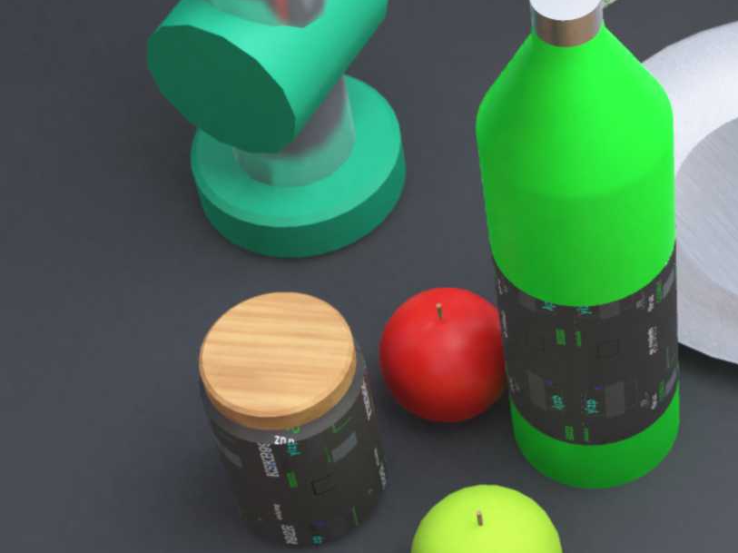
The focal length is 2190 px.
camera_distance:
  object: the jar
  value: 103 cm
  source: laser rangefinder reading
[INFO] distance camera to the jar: 103 cm.
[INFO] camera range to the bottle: 97.1 cm.
